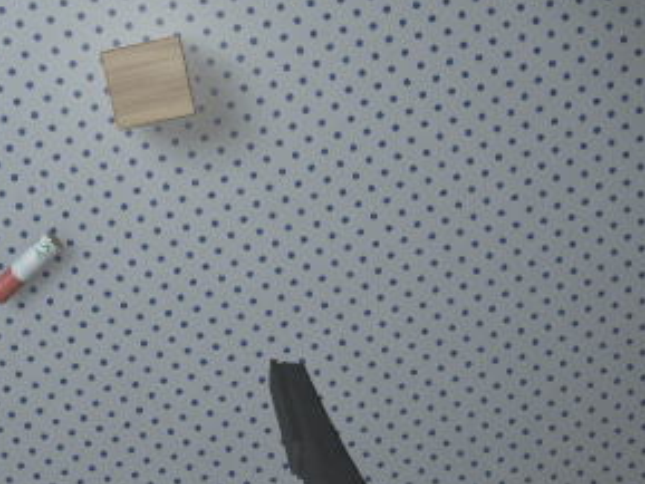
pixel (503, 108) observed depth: 53.1 cm
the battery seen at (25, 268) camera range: 45.6 cm
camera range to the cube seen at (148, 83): 40.1 cm
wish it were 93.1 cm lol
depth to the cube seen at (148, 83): 40.1 cm
